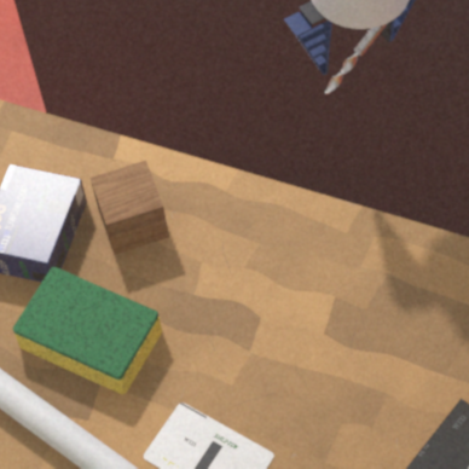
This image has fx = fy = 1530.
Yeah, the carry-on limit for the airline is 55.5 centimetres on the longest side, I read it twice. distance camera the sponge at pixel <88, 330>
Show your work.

Real span ≈ 7.0 cm
Opposite edges: (68, 370), (105, 288)
Span in pixels = √((105 - 68)² + (370 - 288)²) = 90 px
Distance from the camera = focal length · real span / span in pixels = 1530 · 7.0 / 90 = 119.0 cm
